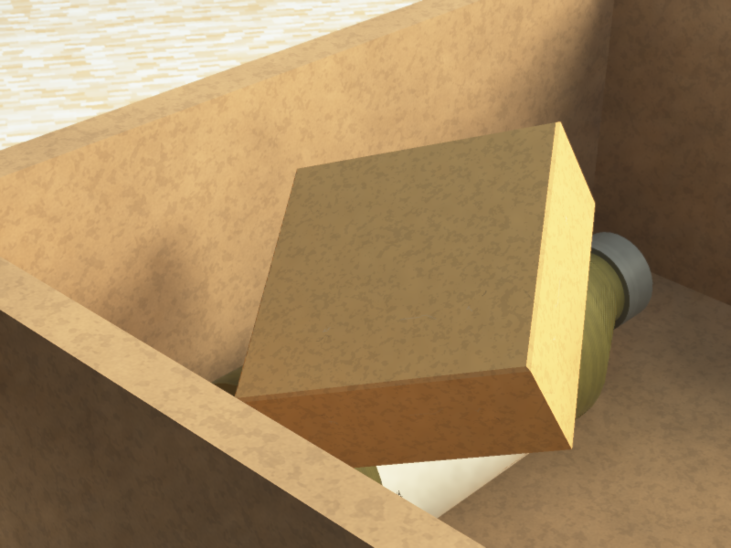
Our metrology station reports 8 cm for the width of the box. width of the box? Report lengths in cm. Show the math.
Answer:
True size = 8.0 cm, as given
So the width is 8.0 cm.
